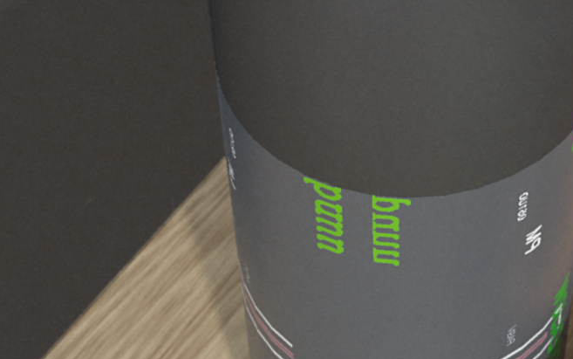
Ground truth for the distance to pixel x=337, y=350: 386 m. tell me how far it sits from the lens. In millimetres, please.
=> It looks closer to 386 millimeters, so I'd double-check that 386 m.
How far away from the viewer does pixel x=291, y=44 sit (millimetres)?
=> 314 millimeters.
